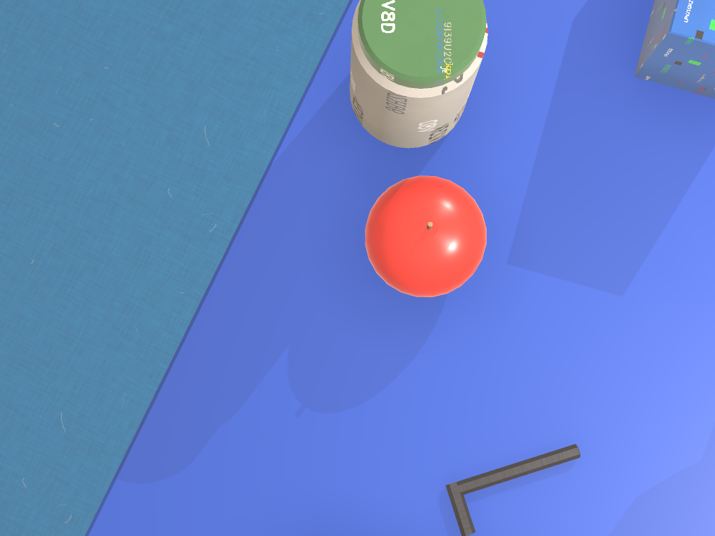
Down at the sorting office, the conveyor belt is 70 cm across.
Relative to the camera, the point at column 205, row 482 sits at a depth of 75.4 cm.
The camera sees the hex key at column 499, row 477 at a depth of 74.9 cm.
